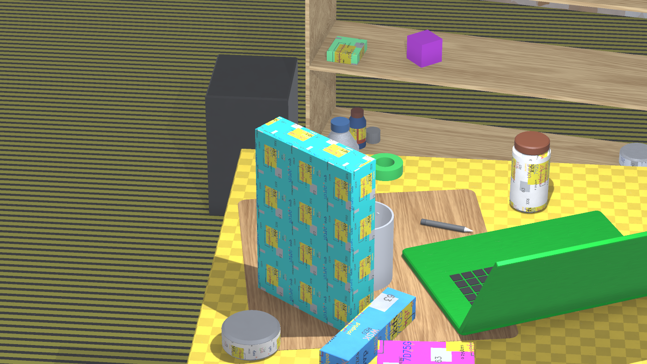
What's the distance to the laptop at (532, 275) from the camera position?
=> 8.8 feet.
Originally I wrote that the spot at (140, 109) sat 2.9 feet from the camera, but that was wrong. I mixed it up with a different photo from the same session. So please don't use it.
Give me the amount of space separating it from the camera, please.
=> 17 feet.
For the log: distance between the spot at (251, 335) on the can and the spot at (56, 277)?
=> 5.9 feet.
